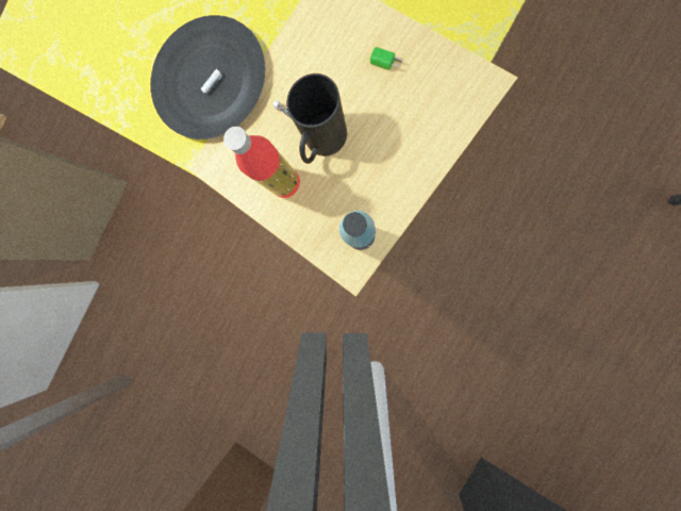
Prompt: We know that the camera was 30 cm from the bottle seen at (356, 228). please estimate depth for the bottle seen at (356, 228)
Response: 30 cm

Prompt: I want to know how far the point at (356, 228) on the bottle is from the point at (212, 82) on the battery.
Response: 45.9 cm

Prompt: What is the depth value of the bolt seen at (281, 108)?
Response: 46.7 cm

